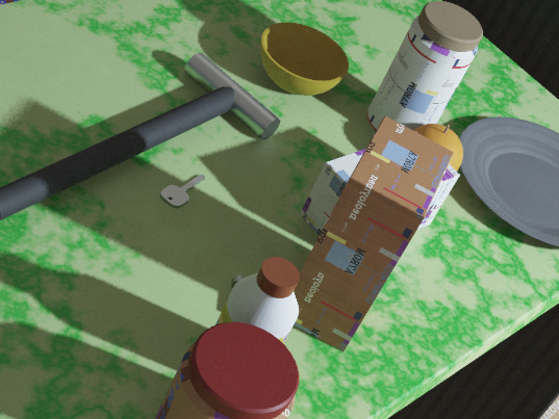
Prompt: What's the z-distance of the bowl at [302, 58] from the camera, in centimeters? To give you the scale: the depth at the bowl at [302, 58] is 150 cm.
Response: 150 cm.

